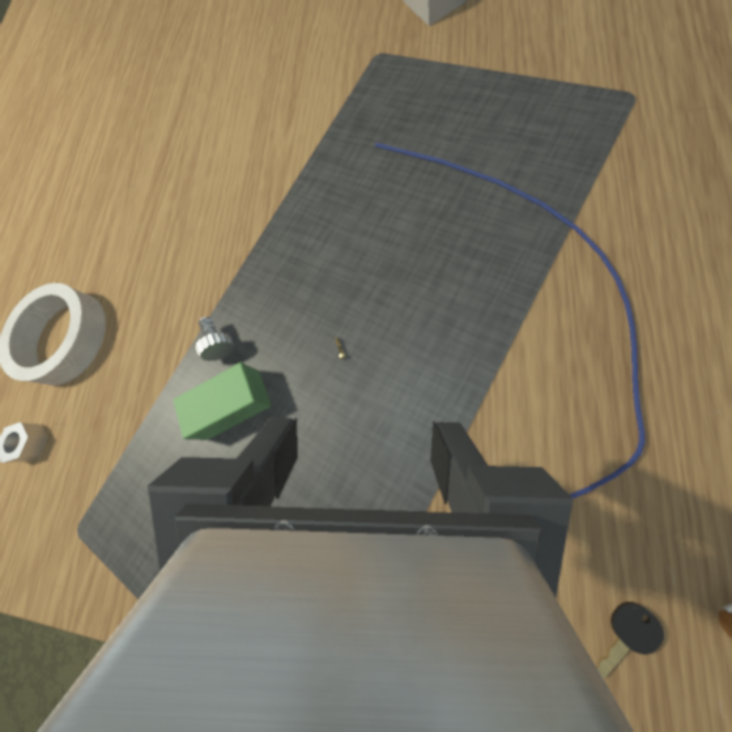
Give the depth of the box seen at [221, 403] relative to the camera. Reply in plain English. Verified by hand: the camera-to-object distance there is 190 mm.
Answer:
That's 190 mm.
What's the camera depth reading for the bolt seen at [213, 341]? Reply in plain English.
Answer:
The camera is 202 mm from the bolt seen at [213, 341].
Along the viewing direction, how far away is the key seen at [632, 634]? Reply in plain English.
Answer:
The camera is 139 mm from the key seen at [632, 634].
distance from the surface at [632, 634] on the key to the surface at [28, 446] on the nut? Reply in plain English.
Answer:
It comes to 363 mm.
